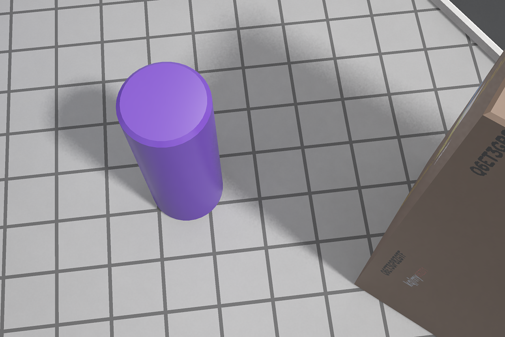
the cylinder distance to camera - 18.7cm
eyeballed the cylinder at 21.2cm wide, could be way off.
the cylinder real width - 2.9cm
